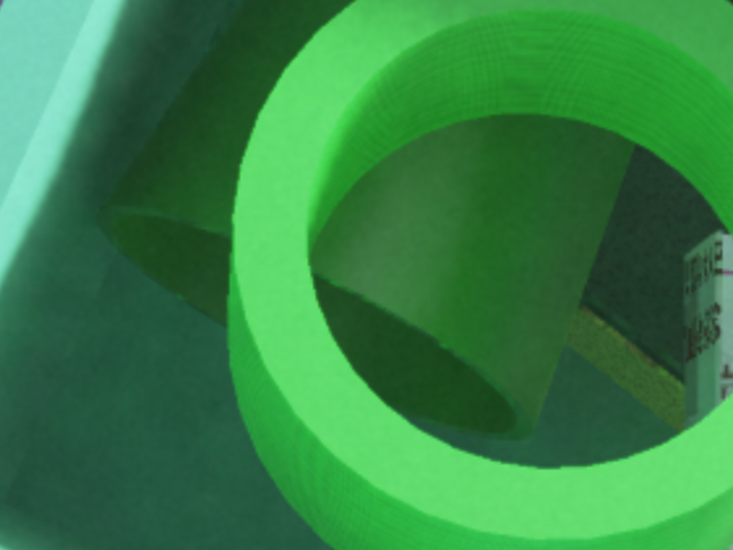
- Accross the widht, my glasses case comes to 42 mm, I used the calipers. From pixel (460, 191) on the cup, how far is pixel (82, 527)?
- approximately 165 mm
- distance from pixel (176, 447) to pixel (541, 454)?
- approximately 70 mm
